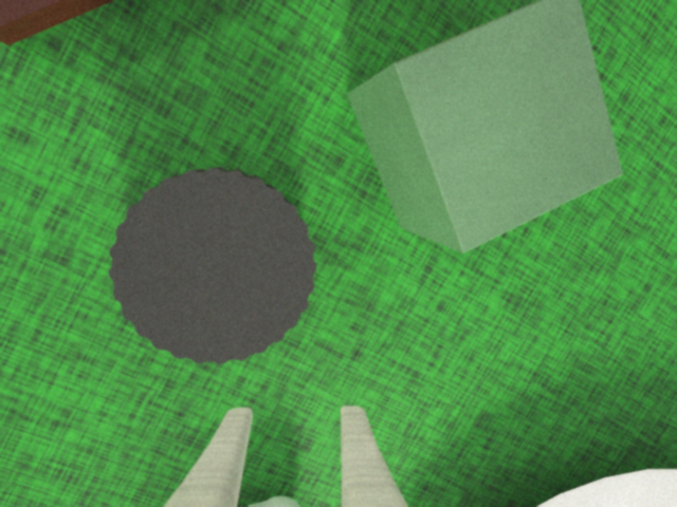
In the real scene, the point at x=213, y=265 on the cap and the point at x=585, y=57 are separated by 11.2 centimetres, point to point.
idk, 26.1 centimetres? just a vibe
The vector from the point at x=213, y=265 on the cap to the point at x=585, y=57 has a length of 11.2 centimetres.
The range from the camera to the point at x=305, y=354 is 17.2 centimetres.
